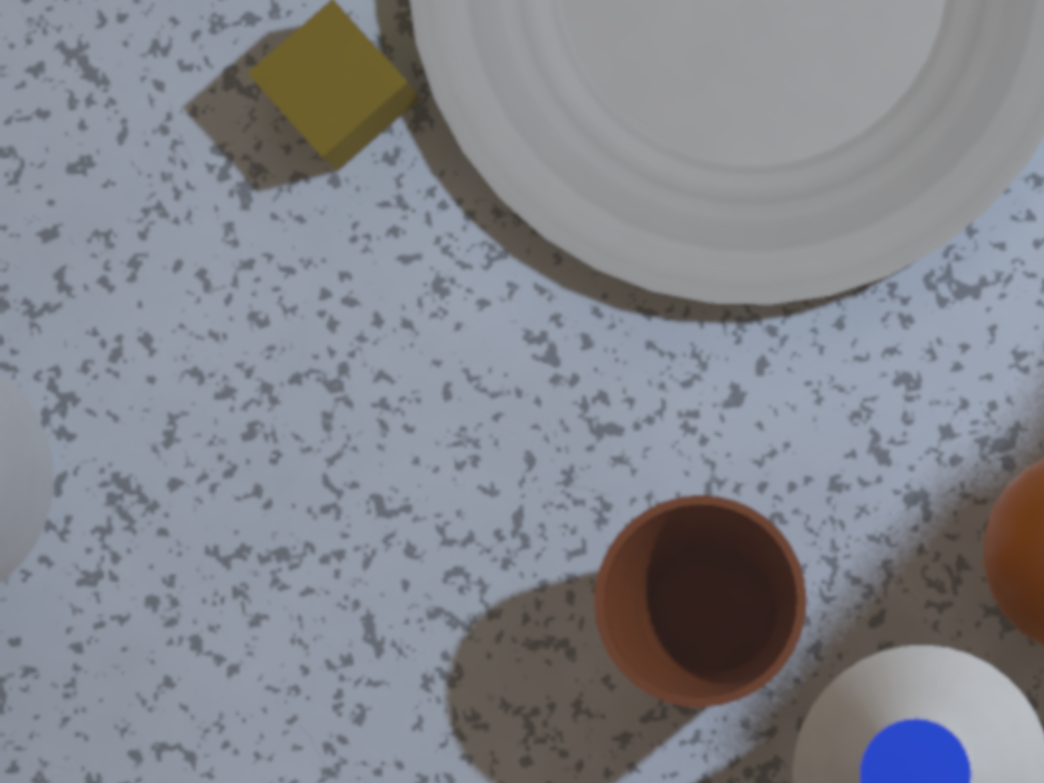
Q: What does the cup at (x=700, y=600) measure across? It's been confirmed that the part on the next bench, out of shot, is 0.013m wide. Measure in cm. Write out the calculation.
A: Distance from the camera ≈ 147.7 cm
Edges: (594, 601), (805, 601)
Apparent span = 805 − 594 = 211 px
Focal length ≈ 4630 px
Real span = distance from the camera × apparent span ÷ focal length = 147.7 × 211 ÷ 4630 = 6.7 cm
